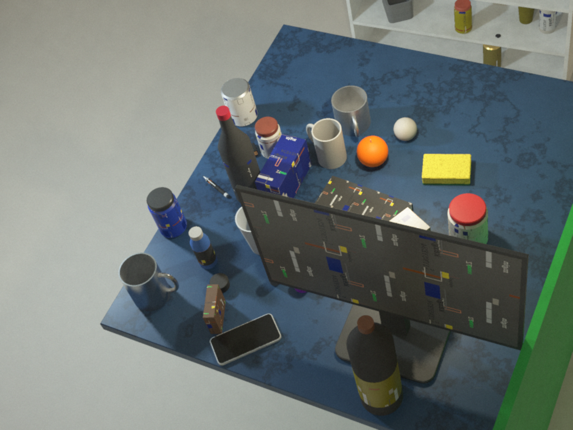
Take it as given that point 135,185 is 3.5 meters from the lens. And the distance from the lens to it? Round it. 3.5 meters.
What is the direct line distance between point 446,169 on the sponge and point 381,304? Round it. 0.5 meters.
